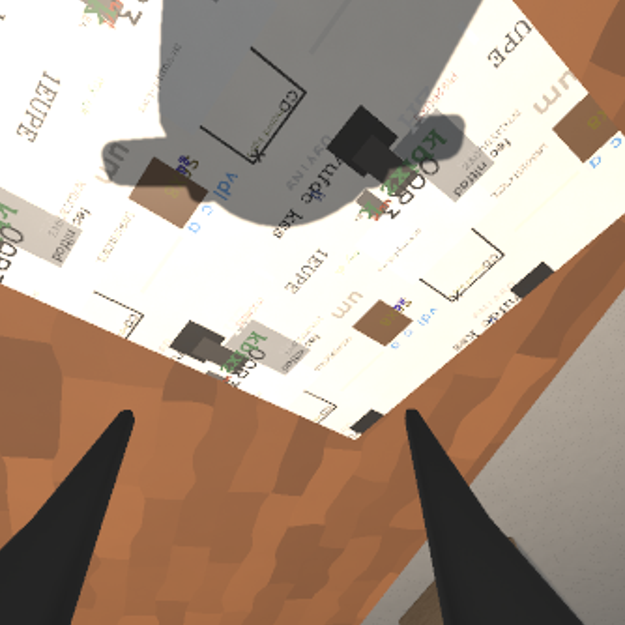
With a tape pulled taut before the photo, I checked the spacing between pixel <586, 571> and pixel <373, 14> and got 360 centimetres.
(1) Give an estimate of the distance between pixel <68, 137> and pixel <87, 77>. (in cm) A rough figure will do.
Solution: 3
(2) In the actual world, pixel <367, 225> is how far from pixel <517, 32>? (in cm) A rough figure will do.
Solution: 12
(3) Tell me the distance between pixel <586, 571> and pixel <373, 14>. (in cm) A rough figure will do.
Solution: 360
